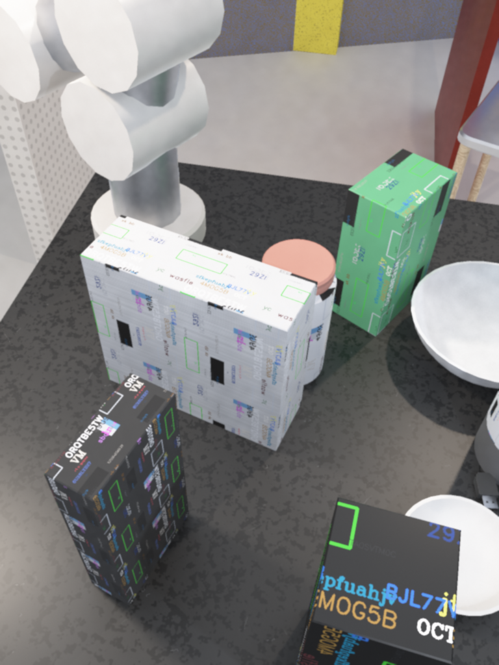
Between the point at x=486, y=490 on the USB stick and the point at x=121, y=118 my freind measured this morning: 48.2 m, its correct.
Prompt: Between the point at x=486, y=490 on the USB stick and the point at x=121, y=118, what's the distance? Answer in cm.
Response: Roughly 48.2 centimeters. The 48.2 m figure must have the wrong number or unit.

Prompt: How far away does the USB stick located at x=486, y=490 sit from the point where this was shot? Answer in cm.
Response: 56.1 centimeters

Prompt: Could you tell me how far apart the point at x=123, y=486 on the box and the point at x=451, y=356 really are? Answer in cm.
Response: 40.4 centimeters

